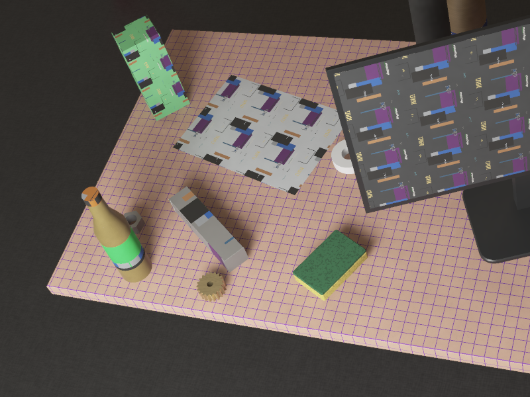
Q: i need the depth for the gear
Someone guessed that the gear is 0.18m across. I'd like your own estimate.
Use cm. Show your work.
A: Real size ≈ 5.0 cm
Edge pixels: (199, 293), (224, 280)
Size in pixels = √((224 - 199)² + (293 - 280)²) = 28 px
Focal length ≈ 1020 px
Distance from the camera = focal length · real size / size in pixels = 1020 · 5.0 / 28 = 182.1 cm
